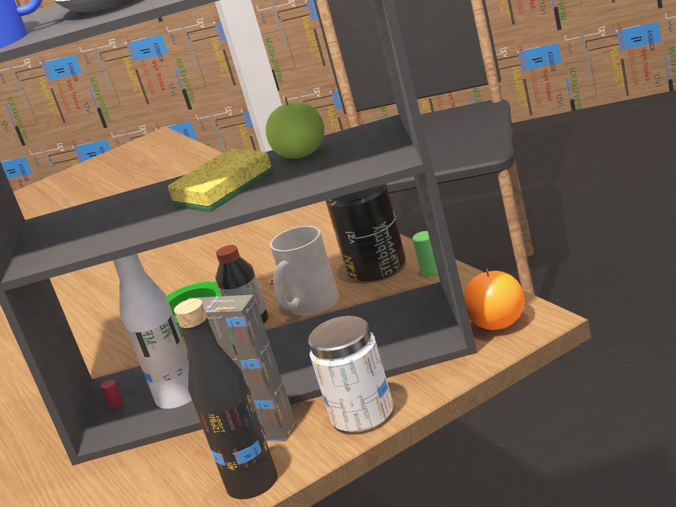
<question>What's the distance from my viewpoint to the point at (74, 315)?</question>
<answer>The camera is separated from the point at (74, 315) by 1.77 metres.</answer>
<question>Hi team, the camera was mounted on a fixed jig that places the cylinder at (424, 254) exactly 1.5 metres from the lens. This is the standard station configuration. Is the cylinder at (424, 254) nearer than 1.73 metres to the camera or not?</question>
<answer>yes</answer>
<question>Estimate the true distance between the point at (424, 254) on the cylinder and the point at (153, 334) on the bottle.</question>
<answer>Straight-line distance, the point at (424, 254) on the cylinder to the point at (153, 334) on the bottle: 0.39 metres.</answer>
